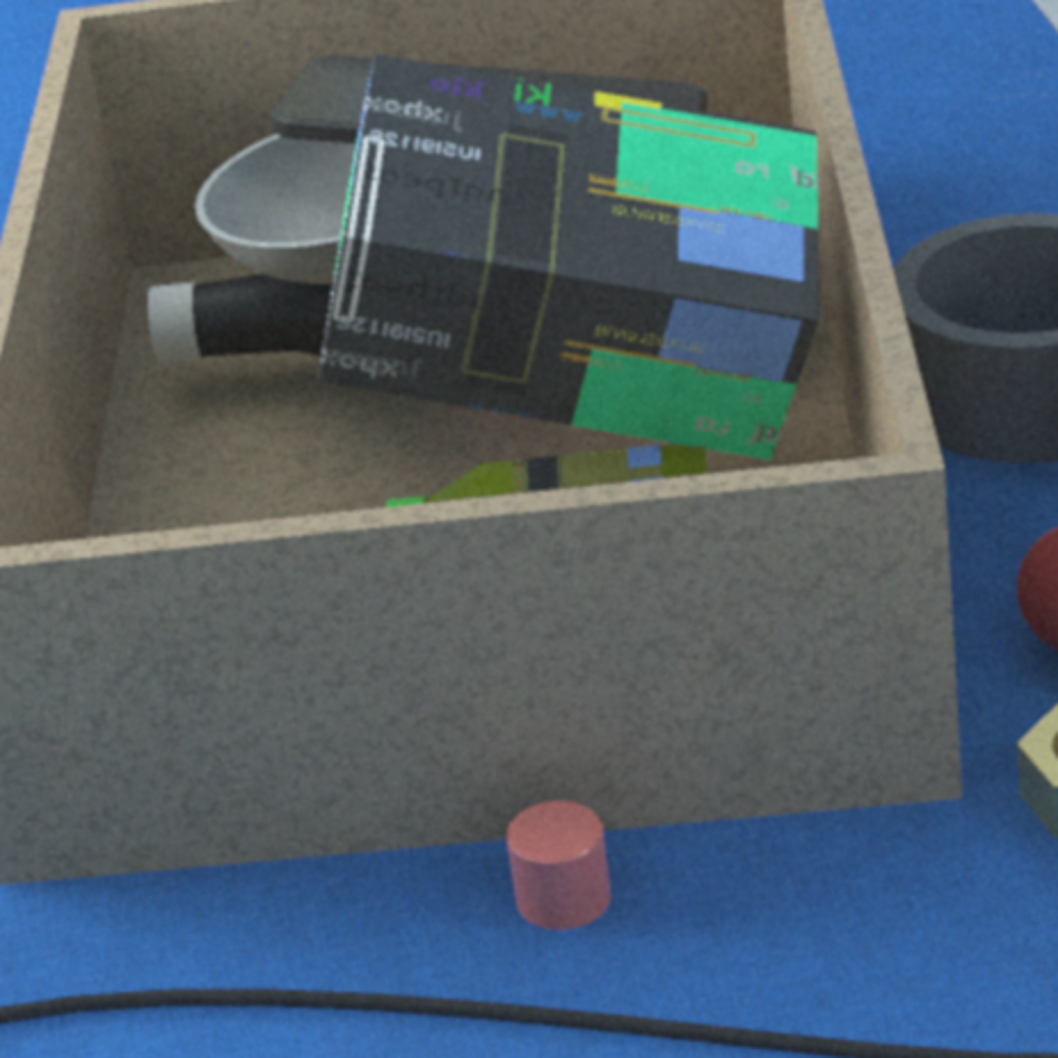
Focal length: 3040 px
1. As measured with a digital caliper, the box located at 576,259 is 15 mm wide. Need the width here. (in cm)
Roughly 15.4 cm. The 15 mm figure must have the wrong number or unit.
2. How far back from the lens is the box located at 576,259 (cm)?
98 cm
